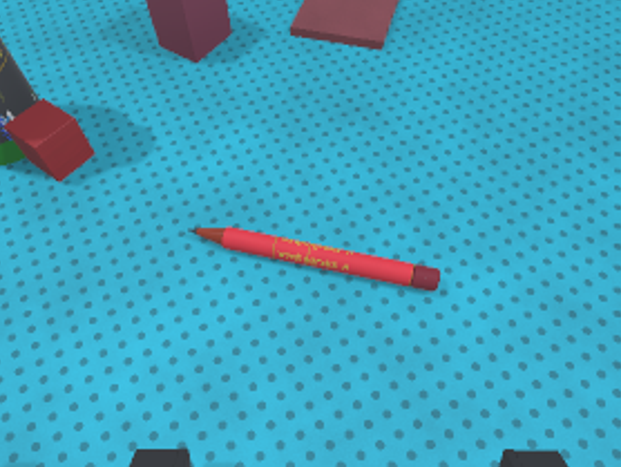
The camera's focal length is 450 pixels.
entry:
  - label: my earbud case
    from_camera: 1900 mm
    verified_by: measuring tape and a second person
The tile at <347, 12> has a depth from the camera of 349 mm.
